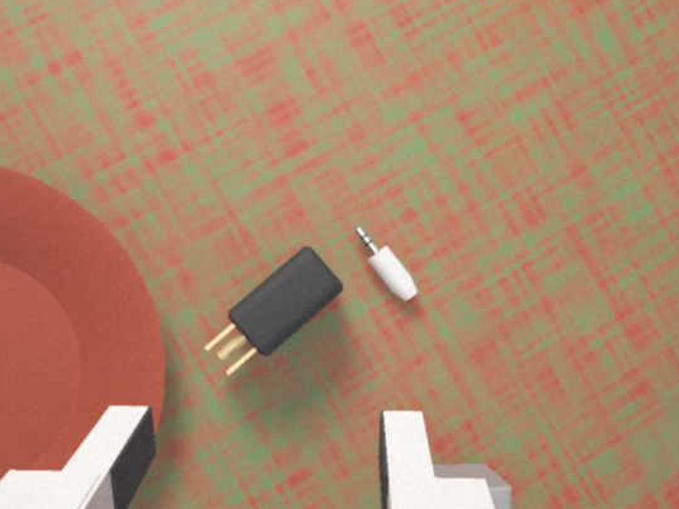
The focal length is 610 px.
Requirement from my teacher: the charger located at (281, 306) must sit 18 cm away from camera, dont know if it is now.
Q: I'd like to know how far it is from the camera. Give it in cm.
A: Approx. 23 cm.
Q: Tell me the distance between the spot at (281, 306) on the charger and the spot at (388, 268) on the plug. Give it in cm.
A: Approx. 5 cm.
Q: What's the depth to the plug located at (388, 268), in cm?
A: Approx. 26 cm.
